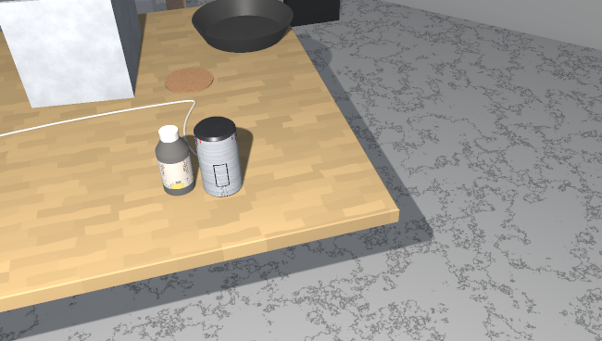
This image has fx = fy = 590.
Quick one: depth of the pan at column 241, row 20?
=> ~1.486 meters
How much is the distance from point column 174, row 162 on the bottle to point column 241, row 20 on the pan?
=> ~0.65 meters
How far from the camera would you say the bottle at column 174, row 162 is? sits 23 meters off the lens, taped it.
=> 23 meters can't be right. It looks like about 0.948 meters.
